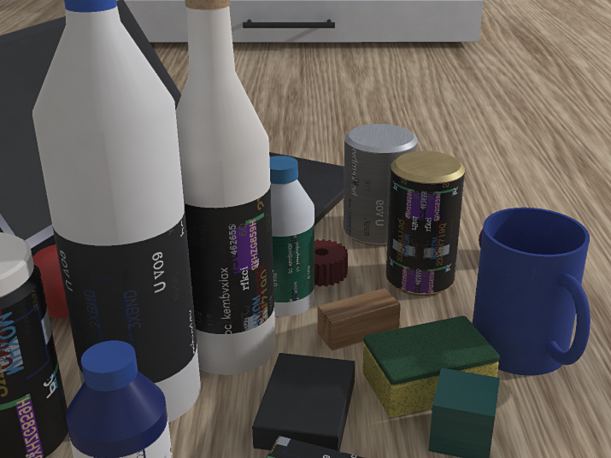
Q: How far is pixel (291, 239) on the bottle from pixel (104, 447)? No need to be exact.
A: ~0.27 m
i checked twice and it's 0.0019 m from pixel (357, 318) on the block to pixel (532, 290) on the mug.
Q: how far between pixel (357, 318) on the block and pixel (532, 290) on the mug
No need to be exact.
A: I think there's been a mix-up: it looks like 0.15 m, not 0.0019 m.
